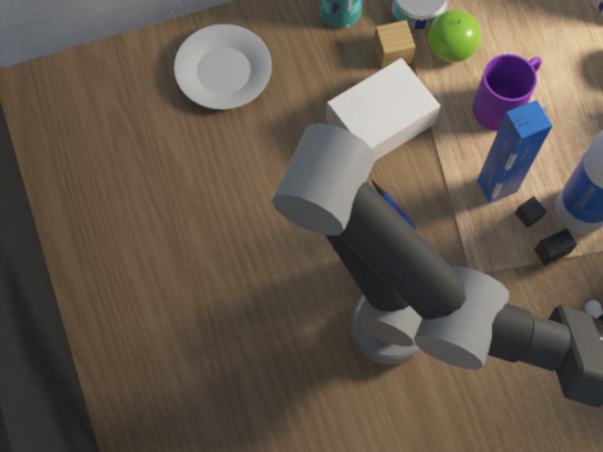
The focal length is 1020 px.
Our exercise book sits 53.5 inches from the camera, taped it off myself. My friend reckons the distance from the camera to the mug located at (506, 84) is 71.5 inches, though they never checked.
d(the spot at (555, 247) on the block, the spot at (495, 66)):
10.9 inches
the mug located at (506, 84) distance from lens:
59.6 inches
